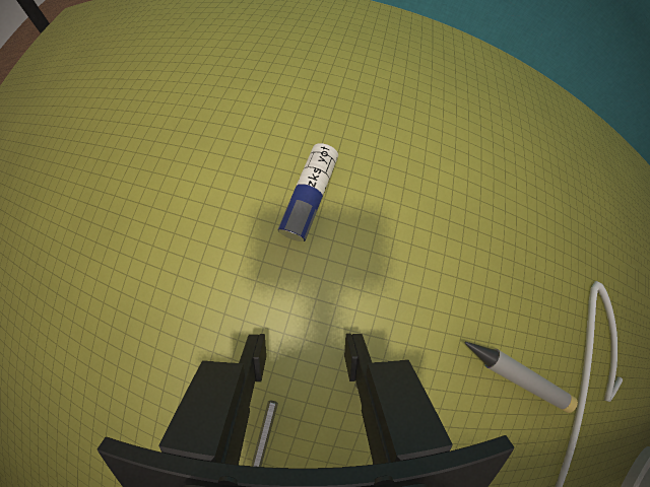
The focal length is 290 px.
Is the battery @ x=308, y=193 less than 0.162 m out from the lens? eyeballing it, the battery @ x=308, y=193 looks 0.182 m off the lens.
yes

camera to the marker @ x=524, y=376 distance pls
Depth: 0.126 m.

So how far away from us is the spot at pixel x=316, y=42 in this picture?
Roughly 0.181 m.

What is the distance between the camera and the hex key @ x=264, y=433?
Roughly 0.116 m.

